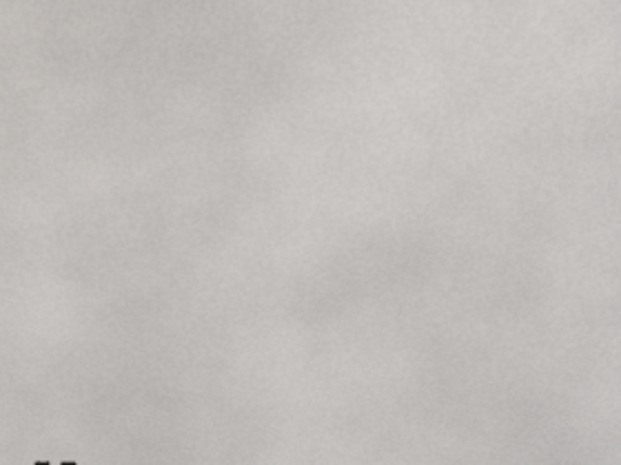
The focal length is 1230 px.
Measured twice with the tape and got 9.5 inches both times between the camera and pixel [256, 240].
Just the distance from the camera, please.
9.5 inches.
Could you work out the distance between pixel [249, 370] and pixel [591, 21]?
3.8 inches.
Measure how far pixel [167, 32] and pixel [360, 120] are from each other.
1.6 inches.
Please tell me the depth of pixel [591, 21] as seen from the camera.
8.8 inches.
